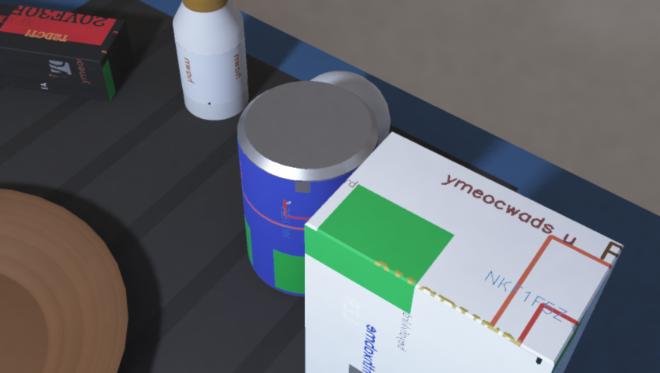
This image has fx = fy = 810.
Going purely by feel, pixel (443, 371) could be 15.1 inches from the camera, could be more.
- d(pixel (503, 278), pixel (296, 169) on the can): 5.5 inches
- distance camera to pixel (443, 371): 12.5 inches
